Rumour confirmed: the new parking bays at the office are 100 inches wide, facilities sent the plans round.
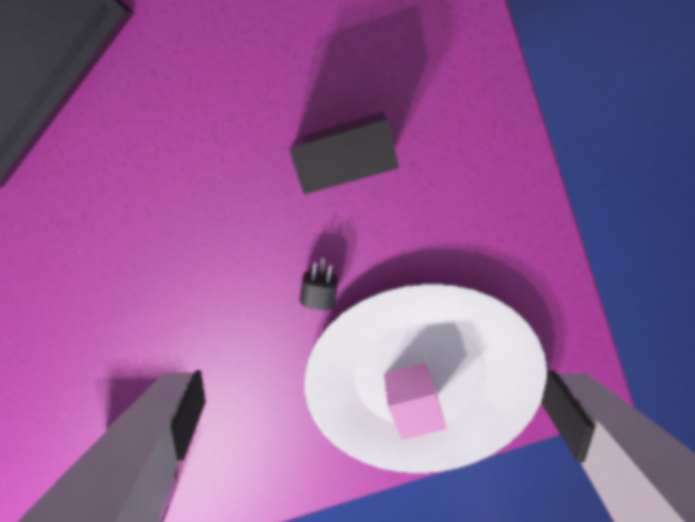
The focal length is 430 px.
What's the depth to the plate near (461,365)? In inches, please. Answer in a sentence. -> The plate near (461,365) is at a depth of 16 inches.
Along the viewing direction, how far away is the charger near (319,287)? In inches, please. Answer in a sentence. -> The charger near (319,287) sits 14 inches from the camera.
